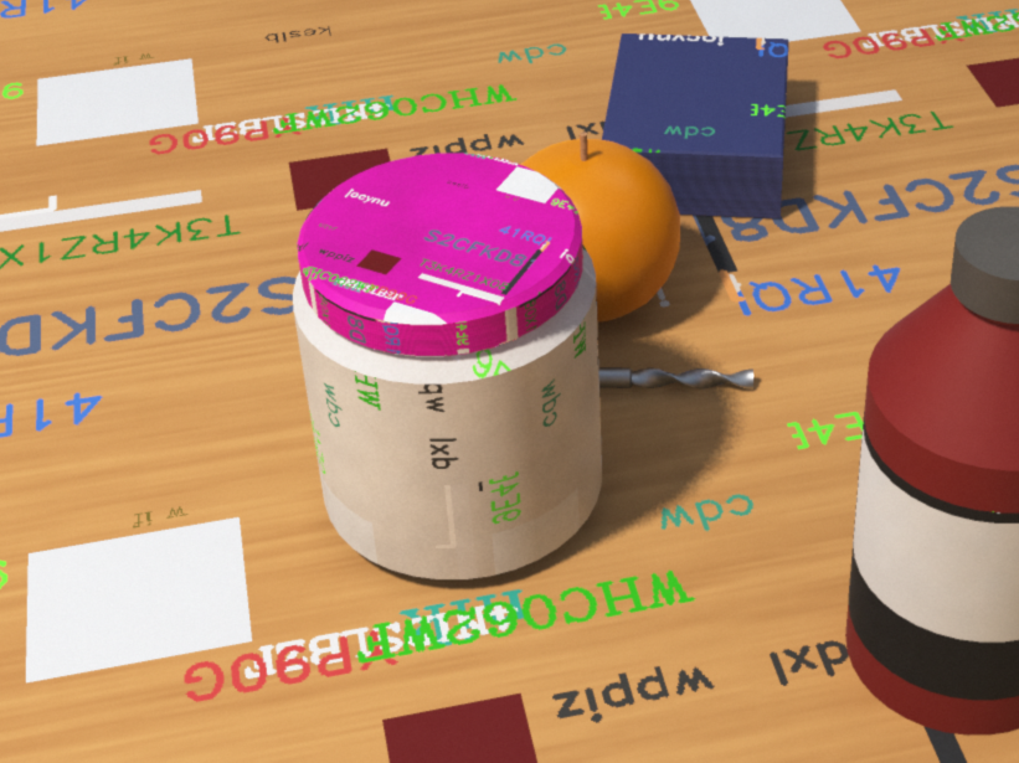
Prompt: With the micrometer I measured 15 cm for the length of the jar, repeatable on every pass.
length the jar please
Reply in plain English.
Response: Along its longest axis, the jar measures 15 cm.

